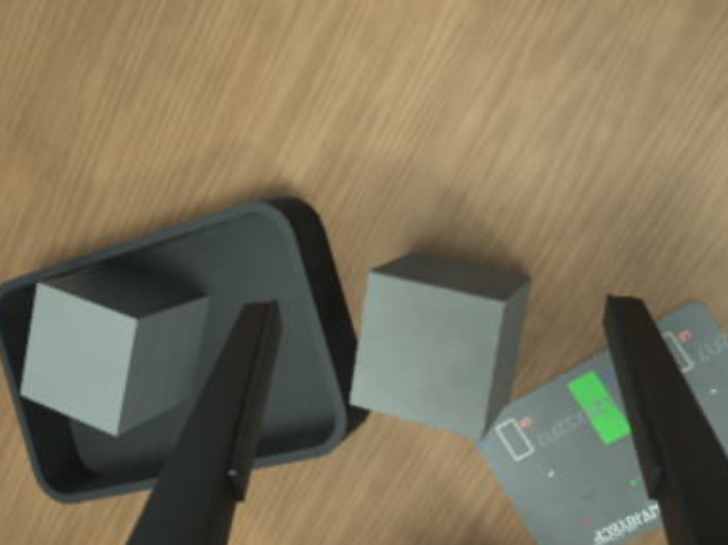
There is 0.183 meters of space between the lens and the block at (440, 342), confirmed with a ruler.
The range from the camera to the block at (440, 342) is 0.183 meters.
